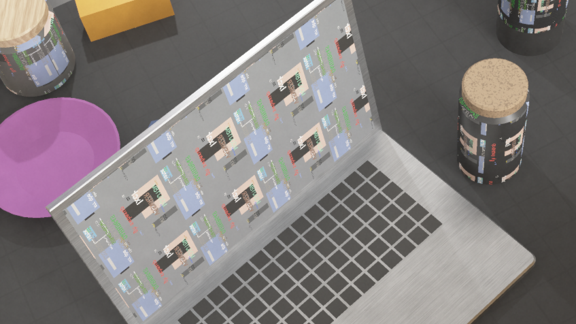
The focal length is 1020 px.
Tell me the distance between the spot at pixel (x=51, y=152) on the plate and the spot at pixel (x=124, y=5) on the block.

Approx. 19.5 cm

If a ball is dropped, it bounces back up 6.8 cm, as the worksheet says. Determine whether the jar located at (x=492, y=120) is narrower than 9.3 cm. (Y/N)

Y

